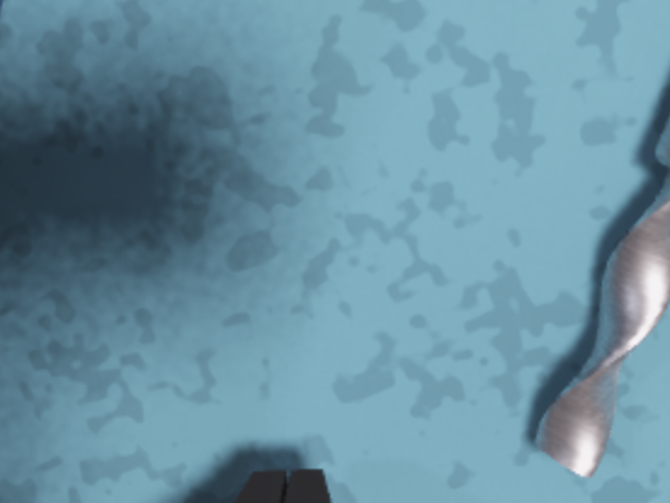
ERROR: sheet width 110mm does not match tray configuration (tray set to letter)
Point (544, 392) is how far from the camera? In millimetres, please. 140mm.
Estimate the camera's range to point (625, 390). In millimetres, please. 138mm.
